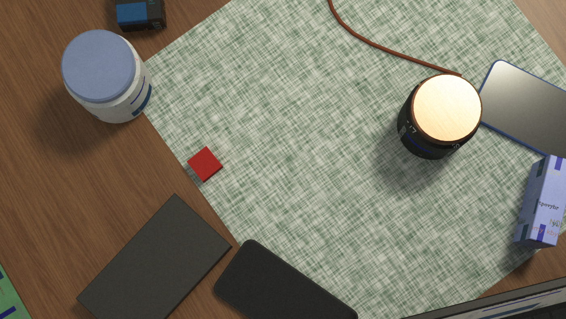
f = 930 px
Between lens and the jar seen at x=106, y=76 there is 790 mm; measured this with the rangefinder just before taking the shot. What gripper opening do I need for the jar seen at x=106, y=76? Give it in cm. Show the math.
Distance from the camera = 79.0 cm (given)
Opposite edges: (80, 103), (134, 49)
Size in the image = √((134 - 80)² + (103 - 49)²) = 76 px
Physical size = distance from the camera × size in the image / focal length = 79.0 × 76 / 930 = 6.5 cm
